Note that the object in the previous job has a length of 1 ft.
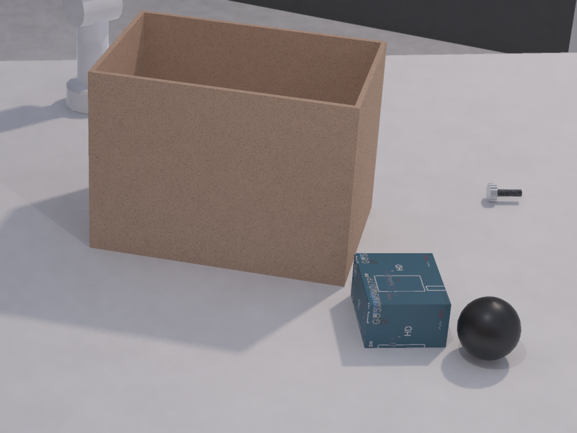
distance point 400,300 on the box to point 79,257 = 1.3 ft
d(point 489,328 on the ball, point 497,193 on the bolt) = 1.2 ft
